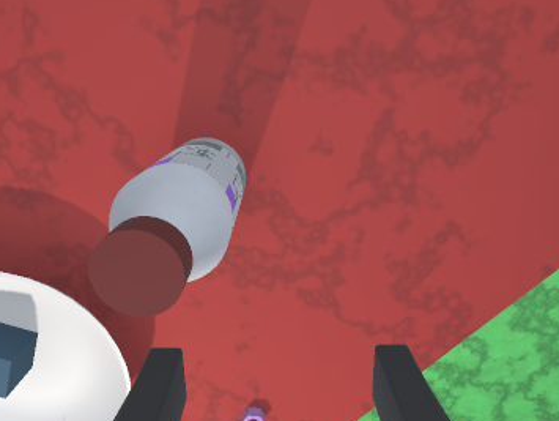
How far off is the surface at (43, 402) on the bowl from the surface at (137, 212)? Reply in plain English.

Somewhere around 25.3 centimeters.

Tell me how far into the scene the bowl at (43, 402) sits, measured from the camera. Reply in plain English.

The depth is 30 centimeters.

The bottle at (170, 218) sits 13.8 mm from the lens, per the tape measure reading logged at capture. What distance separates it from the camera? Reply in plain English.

I think there's been a mix-up: it looks like 13.8 centimeters, not 13.8 mm.

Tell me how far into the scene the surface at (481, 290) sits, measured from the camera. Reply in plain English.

It's 27.9 centimeters away.

